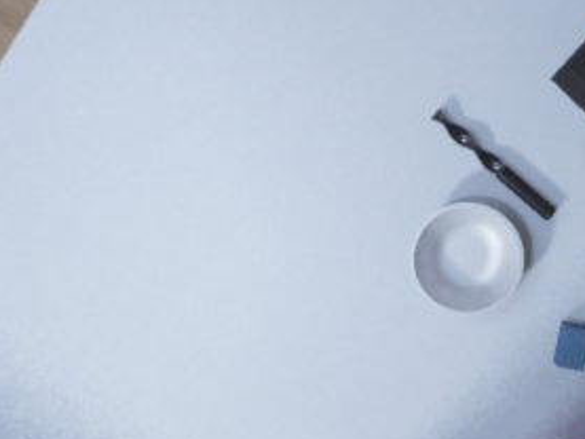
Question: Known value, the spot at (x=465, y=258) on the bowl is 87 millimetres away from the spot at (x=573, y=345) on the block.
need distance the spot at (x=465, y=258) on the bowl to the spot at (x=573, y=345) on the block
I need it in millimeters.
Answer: I get 87 millimetres.

